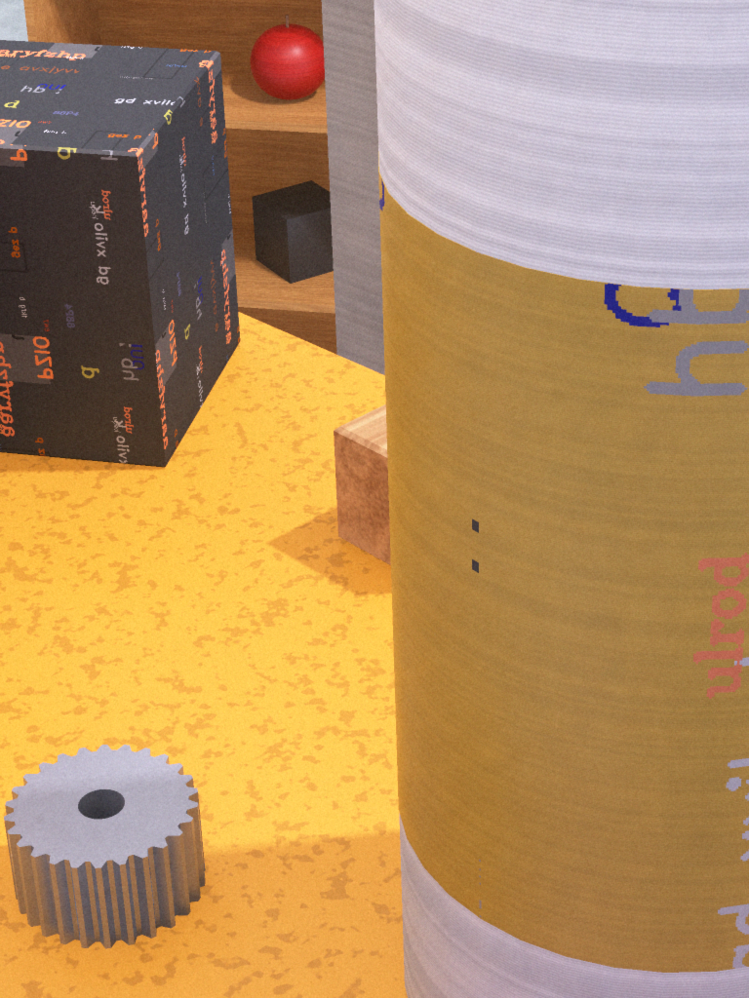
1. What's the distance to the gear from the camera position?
0.398 meters
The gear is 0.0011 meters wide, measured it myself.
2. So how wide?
That 0.0011 meters doesn't fit this picture. I'd estimate 0.035 meters.
